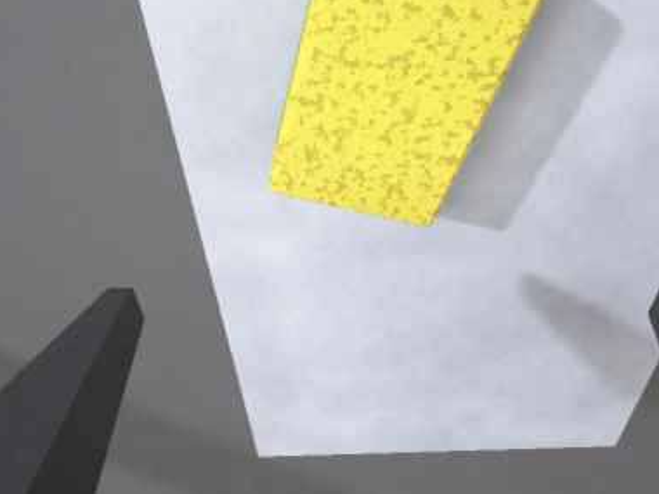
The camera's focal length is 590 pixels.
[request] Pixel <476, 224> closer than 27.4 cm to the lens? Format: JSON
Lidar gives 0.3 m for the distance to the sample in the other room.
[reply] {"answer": true}
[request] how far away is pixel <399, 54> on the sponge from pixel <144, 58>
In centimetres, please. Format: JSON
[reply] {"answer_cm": 8.6}
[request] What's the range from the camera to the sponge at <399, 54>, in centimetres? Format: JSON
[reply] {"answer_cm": 15.7}
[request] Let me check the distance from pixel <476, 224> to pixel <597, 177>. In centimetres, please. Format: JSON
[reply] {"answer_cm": 4.9}
